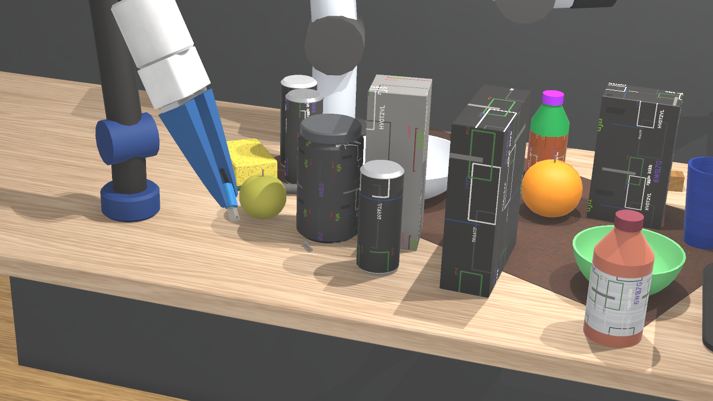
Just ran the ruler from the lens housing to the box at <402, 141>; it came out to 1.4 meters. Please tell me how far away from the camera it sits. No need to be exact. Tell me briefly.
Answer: The depth is 1.4 meters.
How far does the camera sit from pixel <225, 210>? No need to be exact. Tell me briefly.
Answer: Depth: 1.55 meters.
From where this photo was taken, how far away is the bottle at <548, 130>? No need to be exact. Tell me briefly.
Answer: The camera is 1.62 meters from the bottle at <548, 130>.
